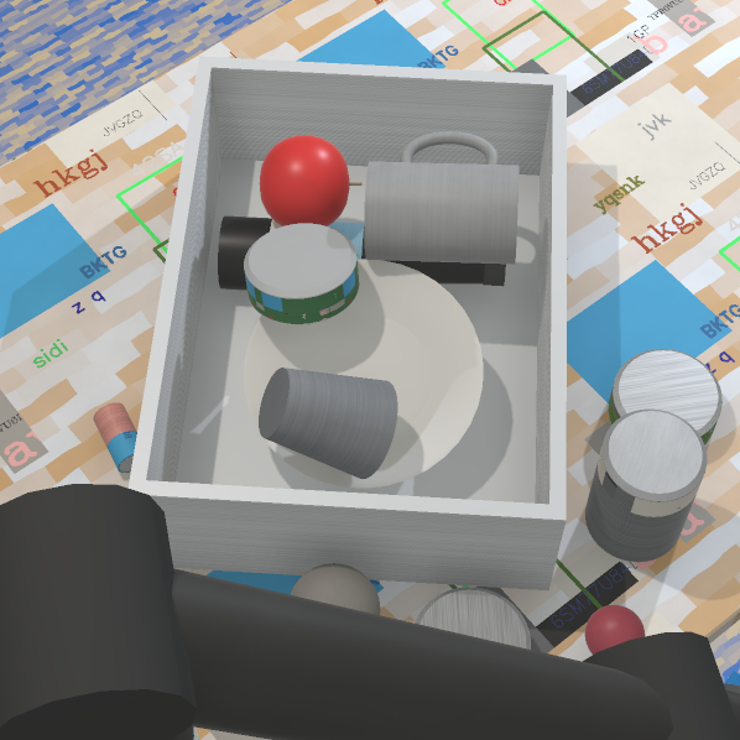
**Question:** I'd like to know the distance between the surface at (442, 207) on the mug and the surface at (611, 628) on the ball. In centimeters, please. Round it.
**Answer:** I'd say 33 centimeters.

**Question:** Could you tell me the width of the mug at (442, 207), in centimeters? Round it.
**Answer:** 11 centimeters or so.

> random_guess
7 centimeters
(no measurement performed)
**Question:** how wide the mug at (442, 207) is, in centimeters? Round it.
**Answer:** Looks like 11 centimeters.

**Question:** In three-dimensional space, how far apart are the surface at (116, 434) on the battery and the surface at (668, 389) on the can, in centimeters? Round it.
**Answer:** Estimated: 43 centimeters.

